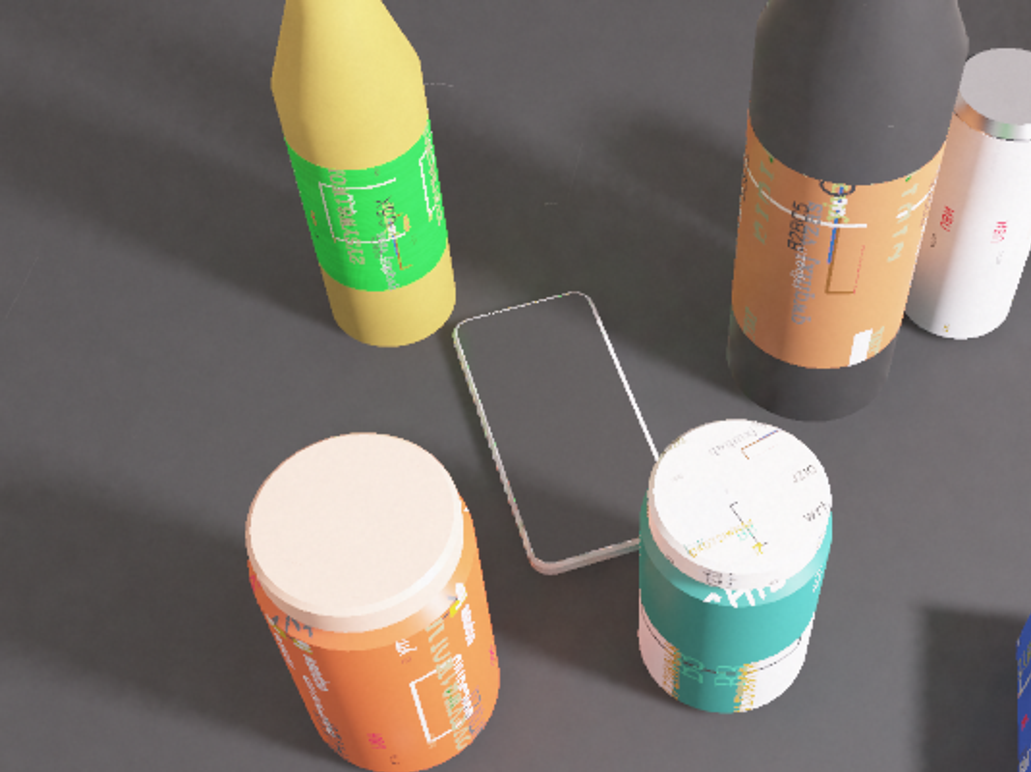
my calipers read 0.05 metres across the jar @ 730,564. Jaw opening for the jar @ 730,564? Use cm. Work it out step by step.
Actual size = 5.0 cm (given)
No estimate is needed, so the answer is 5.0 cm.
